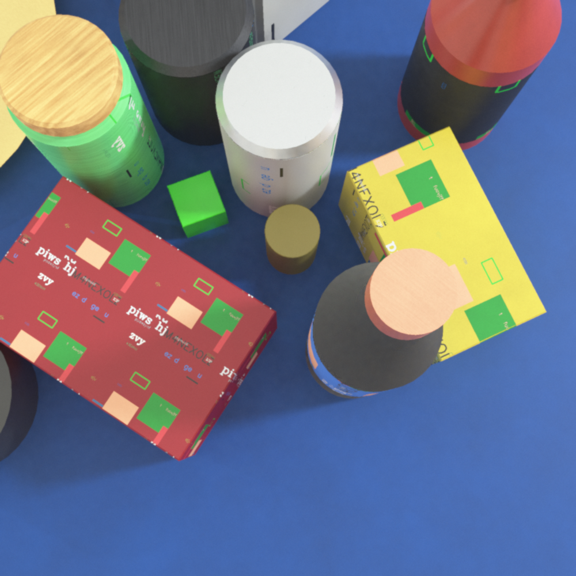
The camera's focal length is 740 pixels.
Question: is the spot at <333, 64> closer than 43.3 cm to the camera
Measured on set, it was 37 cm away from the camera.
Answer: yes

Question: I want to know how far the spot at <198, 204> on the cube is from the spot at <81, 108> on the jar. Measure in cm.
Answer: 8.5

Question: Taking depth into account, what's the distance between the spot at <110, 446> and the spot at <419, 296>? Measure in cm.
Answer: 20.4

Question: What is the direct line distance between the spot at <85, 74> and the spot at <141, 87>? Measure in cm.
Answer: 10.7

